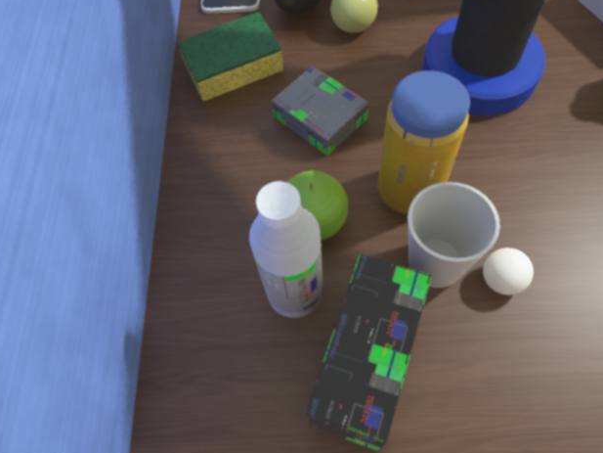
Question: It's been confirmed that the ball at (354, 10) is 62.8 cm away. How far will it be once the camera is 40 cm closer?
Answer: 22.8 cm

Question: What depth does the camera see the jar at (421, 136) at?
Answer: approximately 43.4 cm

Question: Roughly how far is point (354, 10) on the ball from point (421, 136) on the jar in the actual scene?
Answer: approximately 26.7 cm

